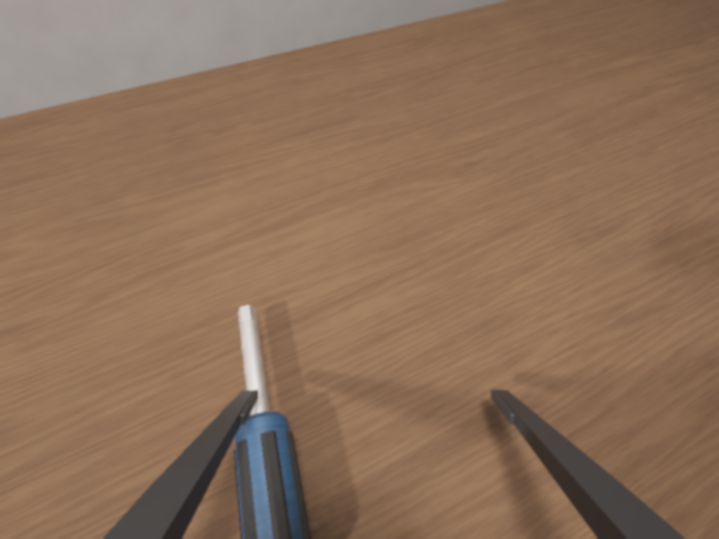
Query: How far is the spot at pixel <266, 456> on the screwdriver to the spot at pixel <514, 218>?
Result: about 21.6 cm
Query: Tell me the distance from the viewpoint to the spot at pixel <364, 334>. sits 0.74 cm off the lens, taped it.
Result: I think there's been a mix-up: it looks like 20.9 cm, not 0.74 cm.
